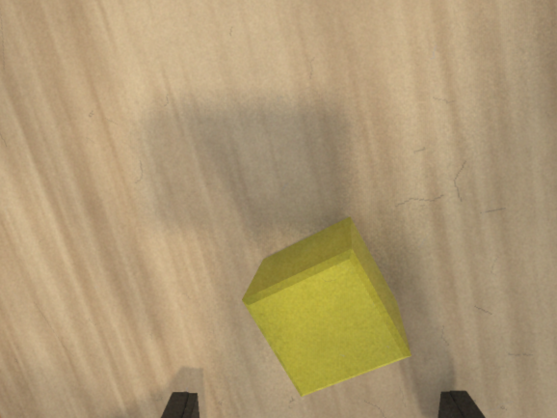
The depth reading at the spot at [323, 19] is 10 centimetres.
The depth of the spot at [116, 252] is 12.7 centimetres.
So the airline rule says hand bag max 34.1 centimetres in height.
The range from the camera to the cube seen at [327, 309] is 8.9 centimetres.
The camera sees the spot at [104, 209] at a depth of 12.4 centimetres.
